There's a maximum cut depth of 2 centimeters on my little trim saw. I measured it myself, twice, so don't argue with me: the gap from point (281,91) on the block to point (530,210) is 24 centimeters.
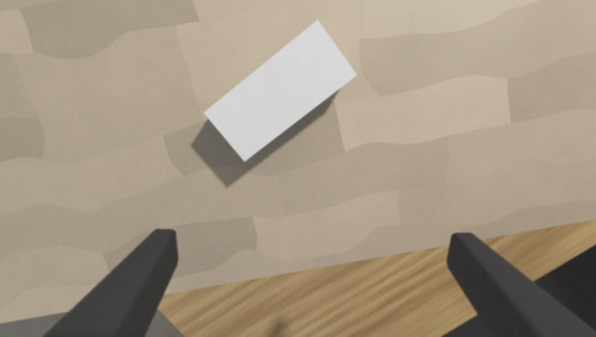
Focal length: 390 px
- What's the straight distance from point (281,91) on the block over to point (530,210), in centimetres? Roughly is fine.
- 24 centimeters
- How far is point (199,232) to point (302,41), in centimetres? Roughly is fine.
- 19 centimeters
